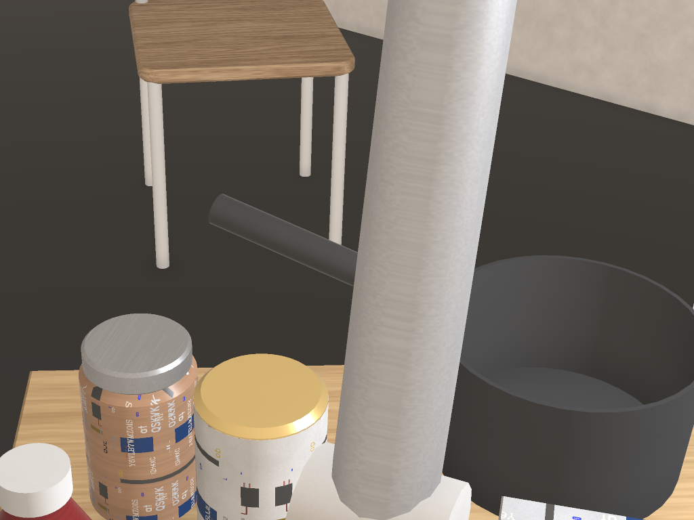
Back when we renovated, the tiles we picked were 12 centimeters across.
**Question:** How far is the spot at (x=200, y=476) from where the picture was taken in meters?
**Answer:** About 0.669 m

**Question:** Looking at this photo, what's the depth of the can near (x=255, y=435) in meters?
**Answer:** About 0.631 m

